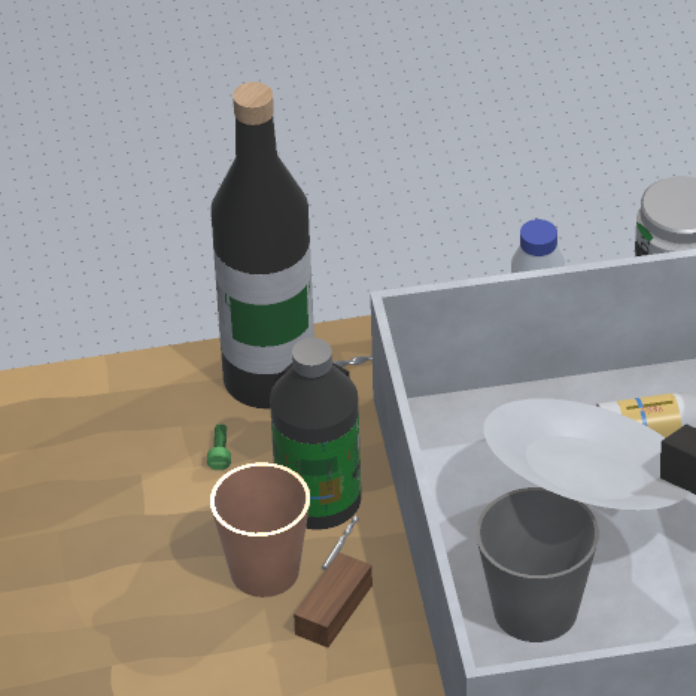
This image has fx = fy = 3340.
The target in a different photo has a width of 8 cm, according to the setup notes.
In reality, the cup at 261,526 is 7 cm wide.
